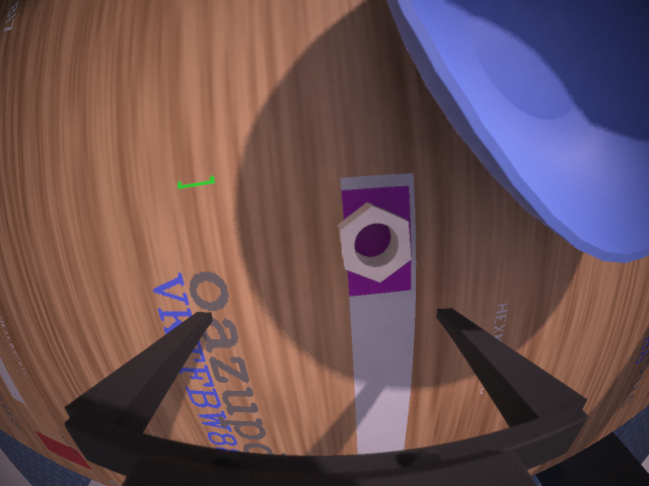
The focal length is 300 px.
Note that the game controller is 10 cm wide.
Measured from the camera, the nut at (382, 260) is 11.5 cm away.
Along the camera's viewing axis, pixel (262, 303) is 12.9 cm out.
